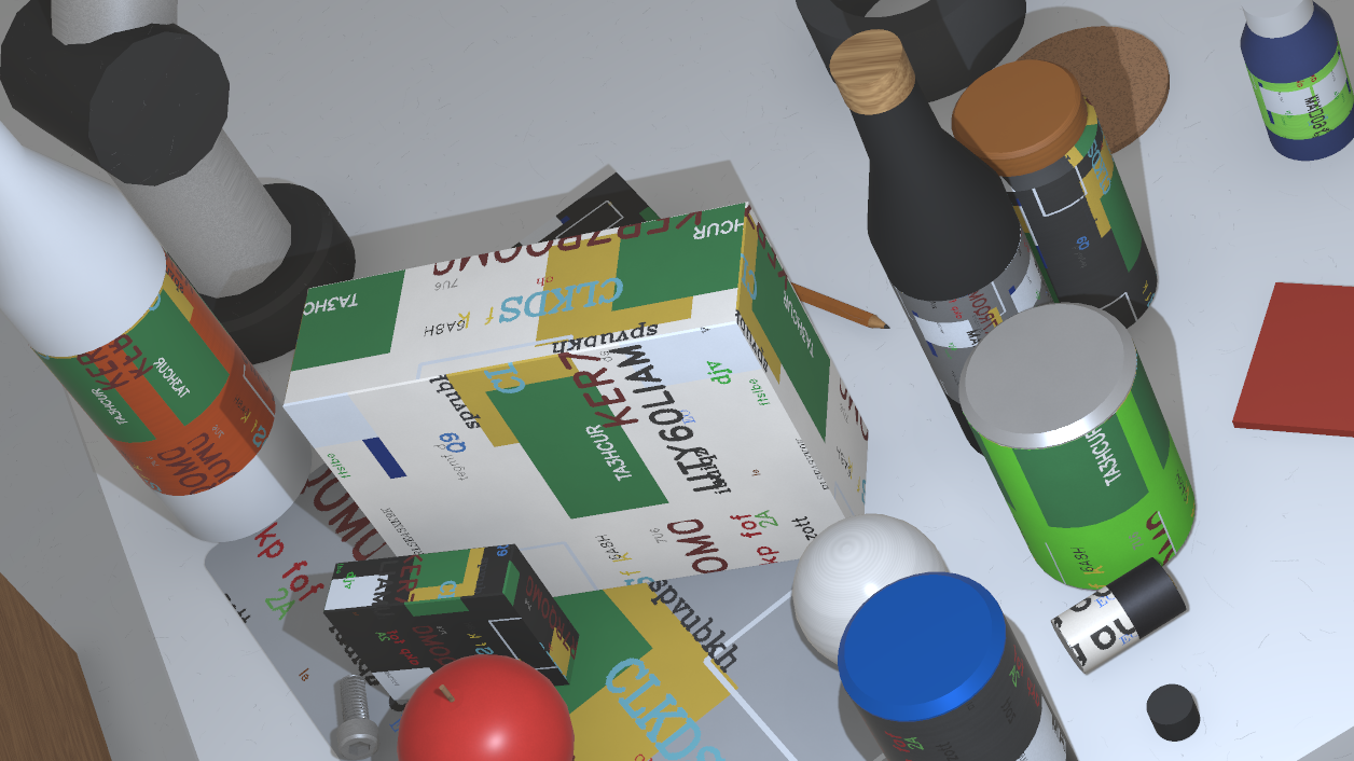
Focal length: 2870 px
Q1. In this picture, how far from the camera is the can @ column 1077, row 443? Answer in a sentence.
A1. The depth of the can @ column 1077, row 443 is 44.7 in.

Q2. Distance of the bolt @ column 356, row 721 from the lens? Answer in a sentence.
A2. The z-distance from the camera to the bolt @ column 356, row 721 is 50.7 in.

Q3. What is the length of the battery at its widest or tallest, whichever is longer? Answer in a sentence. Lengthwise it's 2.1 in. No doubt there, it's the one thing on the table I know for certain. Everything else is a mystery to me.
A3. The true length of the battery, not its pixel size, is 2.1 in.

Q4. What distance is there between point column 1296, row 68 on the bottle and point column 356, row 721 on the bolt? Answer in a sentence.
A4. Going straight from point column 1296, row 68 on the bottle to point column 356, row 721 on the bolt covers 20.6 in.

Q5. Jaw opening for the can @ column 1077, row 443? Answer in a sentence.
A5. In reality, the can @ column 1077, row 443 is 2.9 in wide.

